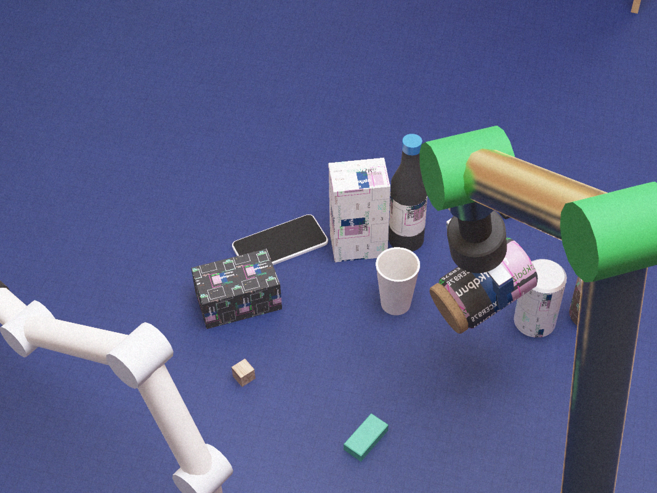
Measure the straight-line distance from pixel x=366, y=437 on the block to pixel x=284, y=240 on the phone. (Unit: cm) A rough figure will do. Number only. 41
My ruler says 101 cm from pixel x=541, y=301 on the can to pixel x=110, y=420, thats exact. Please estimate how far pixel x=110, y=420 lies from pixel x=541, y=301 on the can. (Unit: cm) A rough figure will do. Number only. 101
